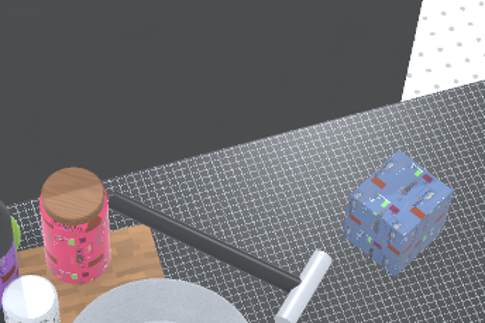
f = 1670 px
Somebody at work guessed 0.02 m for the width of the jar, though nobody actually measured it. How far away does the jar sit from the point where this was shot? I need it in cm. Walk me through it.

True size ≈ 7.9 cm
Opposite edges: (42, 227), (107, 224)
Size in pixels = √((107 - 42)² + (227 - 224)²) = 65 px
Depth = focal length · true size / size in pixels = 1670 · 7.9 / 65 = 203.0 cm
